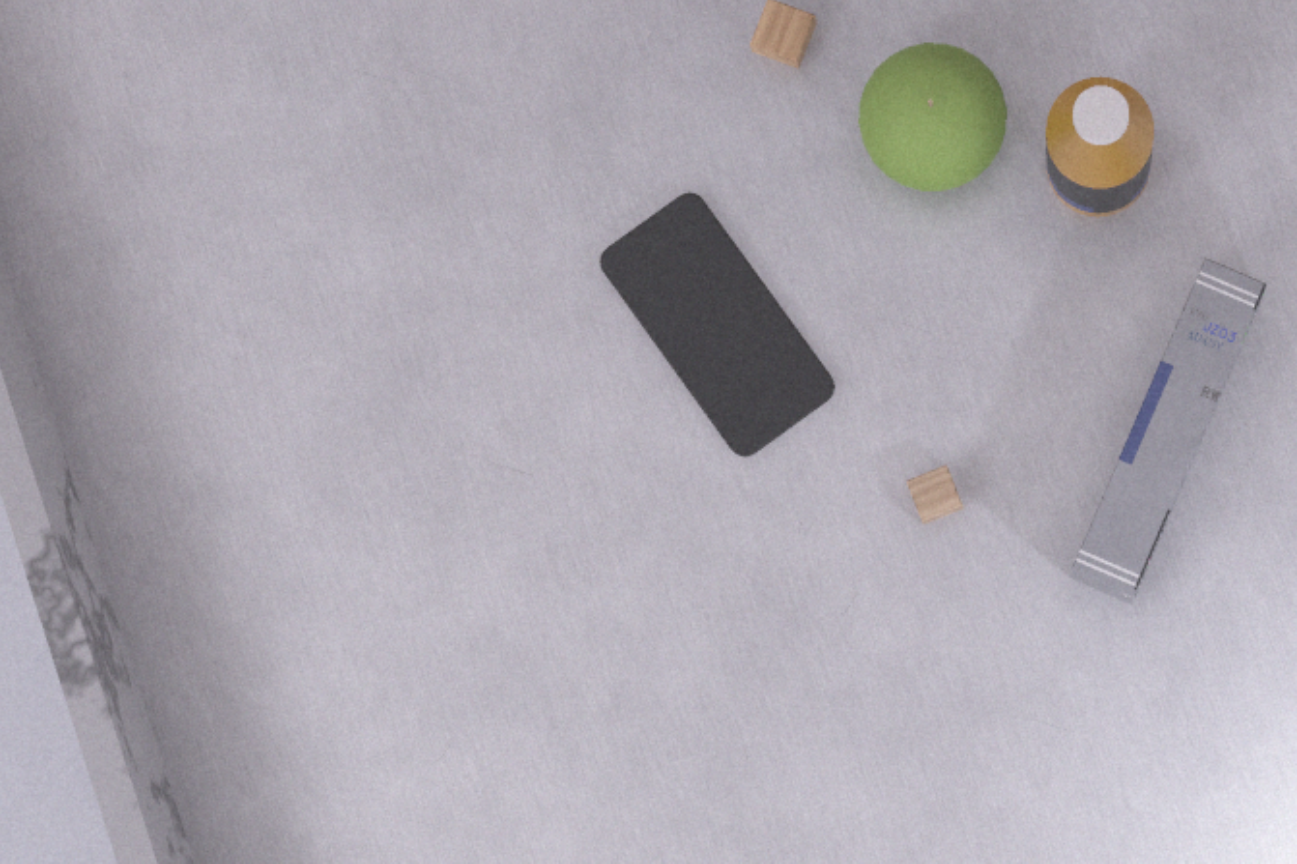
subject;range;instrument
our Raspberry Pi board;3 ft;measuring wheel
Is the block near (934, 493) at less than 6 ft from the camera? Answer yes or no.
no
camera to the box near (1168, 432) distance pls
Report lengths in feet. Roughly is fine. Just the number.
8
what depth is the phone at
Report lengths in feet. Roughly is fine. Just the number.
8
